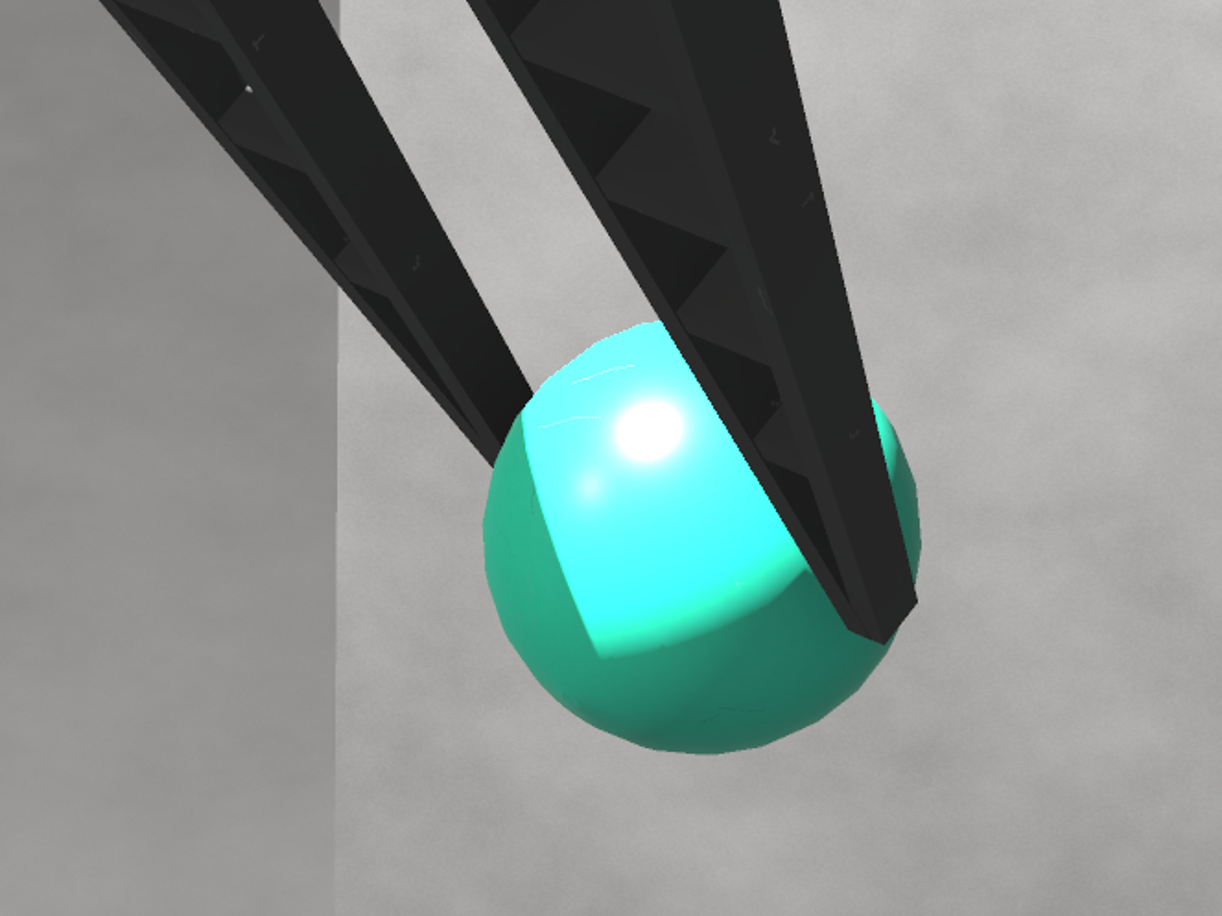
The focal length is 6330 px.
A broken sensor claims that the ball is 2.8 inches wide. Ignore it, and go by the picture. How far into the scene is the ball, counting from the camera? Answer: 21.9 inches
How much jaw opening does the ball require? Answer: 1.5 inches
